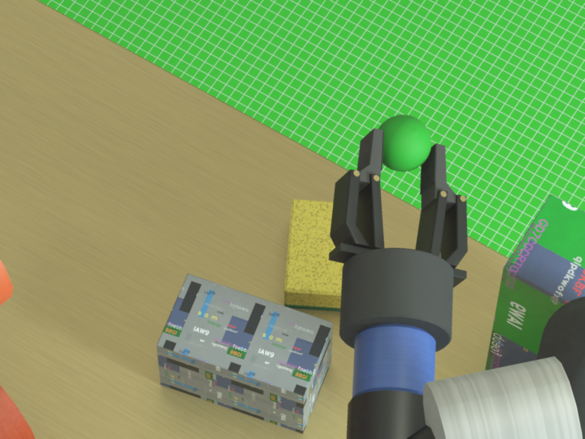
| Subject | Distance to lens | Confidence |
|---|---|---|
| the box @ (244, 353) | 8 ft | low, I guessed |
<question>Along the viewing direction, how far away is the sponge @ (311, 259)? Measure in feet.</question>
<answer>Approximately 6.9 ft</answer>
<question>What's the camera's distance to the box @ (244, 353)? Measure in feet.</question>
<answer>Approximately 6.6 ft</answer>
